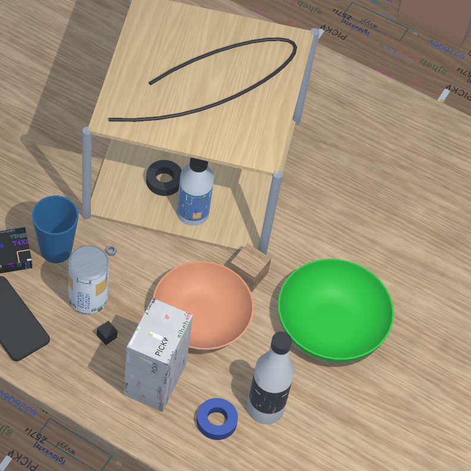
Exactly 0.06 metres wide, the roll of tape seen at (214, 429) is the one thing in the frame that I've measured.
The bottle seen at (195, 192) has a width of 0.05 metres.
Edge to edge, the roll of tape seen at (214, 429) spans 0.06 metres.
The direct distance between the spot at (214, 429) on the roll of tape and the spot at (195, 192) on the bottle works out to 0.37 metres.
